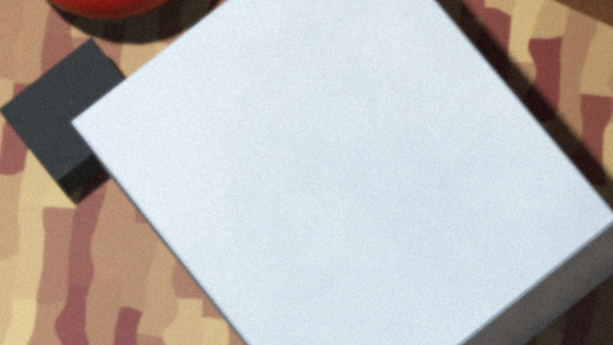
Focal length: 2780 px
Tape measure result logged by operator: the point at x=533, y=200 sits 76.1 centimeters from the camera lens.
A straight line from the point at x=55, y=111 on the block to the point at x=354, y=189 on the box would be 11.9 centimeters long.
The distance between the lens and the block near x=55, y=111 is 84.2 centimeters.
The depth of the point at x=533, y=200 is 76.1 centimeters.
